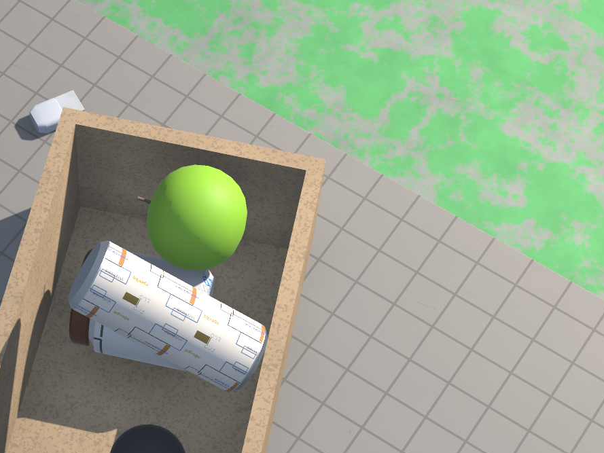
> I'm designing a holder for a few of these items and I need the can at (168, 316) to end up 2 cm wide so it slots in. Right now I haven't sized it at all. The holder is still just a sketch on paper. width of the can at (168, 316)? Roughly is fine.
Approximately 5 cm.
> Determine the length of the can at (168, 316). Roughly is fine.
Approximately 14 cm.
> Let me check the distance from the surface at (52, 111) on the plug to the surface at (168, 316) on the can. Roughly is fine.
Approximately 31 cm.
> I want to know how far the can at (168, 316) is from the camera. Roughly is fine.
Approximately 118 cm.
